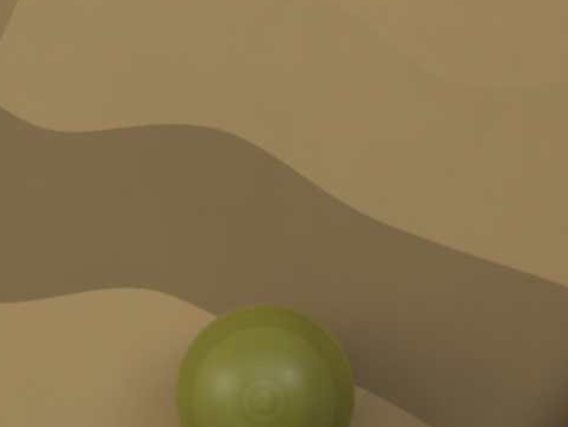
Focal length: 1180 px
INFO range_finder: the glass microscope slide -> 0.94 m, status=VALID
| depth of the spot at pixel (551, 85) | 0.26 m |
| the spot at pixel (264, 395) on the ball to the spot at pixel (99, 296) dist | 0.05 m |
